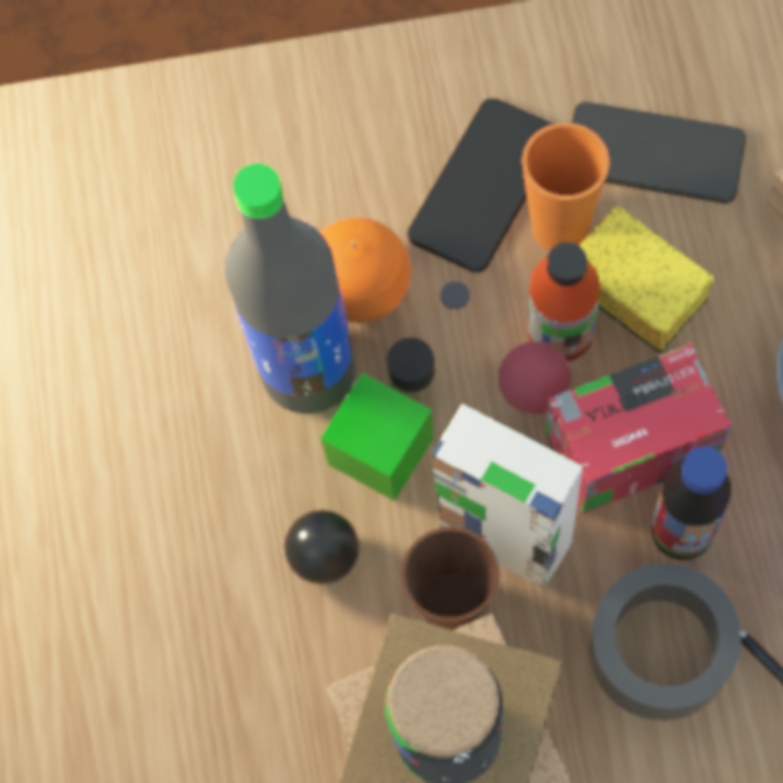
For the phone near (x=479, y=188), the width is 0.07m.
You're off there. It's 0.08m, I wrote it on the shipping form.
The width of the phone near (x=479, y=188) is 0.08m.
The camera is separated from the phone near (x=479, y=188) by 1.53m.
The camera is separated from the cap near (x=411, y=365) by 1.45m.
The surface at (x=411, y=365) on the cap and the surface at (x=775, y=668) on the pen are 0.41m apart.
